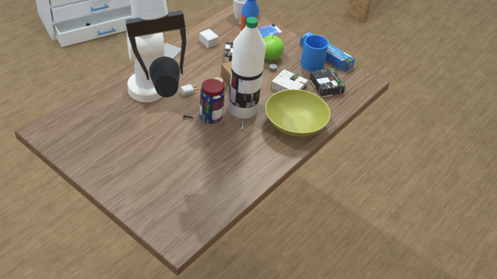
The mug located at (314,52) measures 7 centimeters across.
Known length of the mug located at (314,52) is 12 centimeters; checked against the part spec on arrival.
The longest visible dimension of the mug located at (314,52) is 12 centimeters.
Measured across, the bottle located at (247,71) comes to 9 centimeters.
